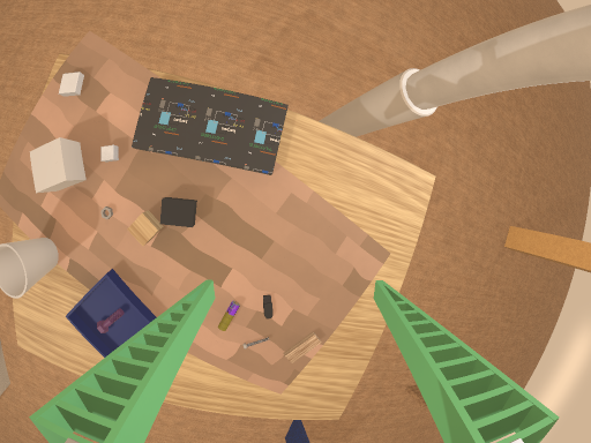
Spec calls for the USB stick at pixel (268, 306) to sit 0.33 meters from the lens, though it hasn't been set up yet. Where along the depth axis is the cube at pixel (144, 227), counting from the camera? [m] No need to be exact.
About 0.33 meters.
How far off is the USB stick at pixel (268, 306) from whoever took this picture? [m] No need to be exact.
0.41 meters.
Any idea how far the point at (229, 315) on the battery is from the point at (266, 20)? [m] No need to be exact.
I'd say 1.37 meters.
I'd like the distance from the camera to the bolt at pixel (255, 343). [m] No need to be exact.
0.41 meters.
